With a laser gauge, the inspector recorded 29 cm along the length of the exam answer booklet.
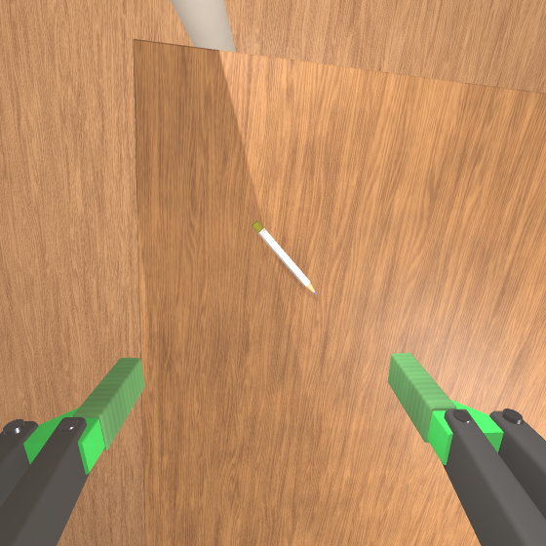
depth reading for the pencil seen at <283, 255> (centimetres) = 38.6
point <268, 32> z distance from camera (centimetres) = 101.7
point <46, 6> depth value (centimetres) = 98.3
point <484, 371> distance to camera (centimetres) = 45.5
